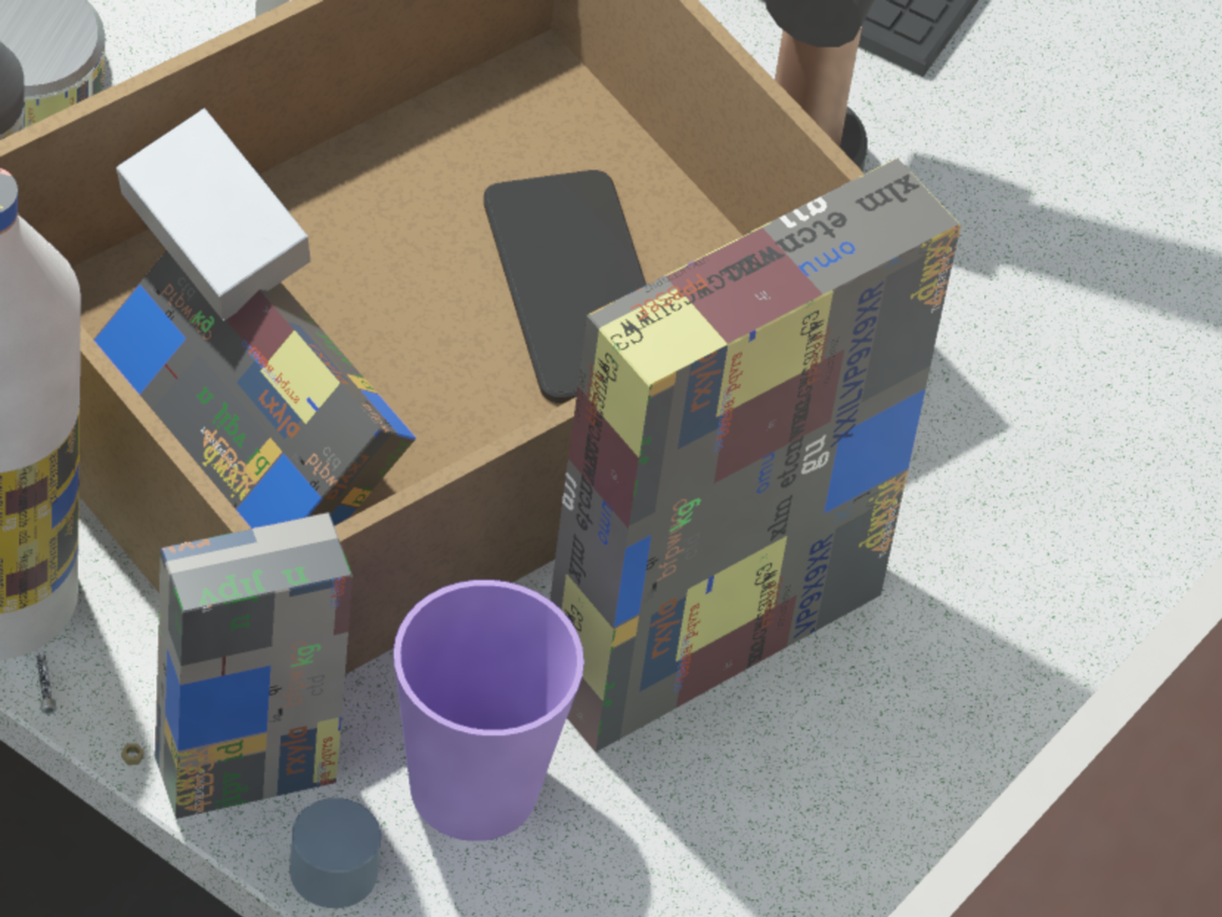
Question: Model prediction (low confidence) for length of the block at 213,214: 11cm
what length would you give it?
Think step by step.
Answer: Distance from the camera ~ 267.3 cm
Edge pixels: (156, 141), (272, 287)
Size in the image = sqrt((272 - 156)**2 + (287 - 141)**2) = 186 px
Focal length ~ 5300 px
Physical size = distance from the camera * size in the image / focal length = 267.3 * 186 / 5300 = 9.4 cm
